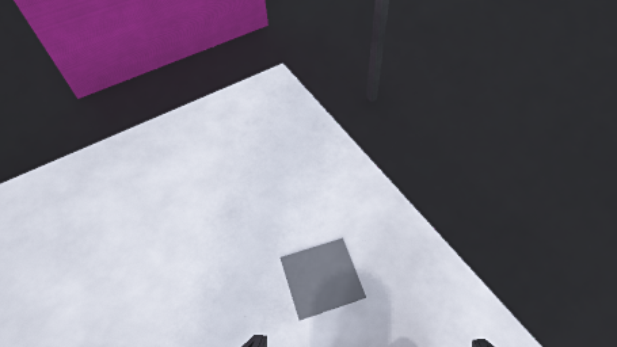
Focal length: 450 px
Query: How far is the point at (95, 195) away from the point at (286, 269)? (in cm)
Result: Roughly 27 cm in a straight line.
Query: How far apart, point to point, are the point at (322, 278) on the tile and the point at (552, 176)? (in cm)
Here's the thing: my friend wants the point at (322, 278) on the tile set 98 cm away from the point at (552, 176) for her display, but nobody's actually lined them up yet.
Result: The distance is about 146 cm.
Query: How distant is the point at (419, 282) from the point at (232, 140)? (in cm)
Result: I get 33 cm.
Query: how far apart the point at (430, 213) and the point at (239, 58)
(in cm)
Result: It's about 112 cm.
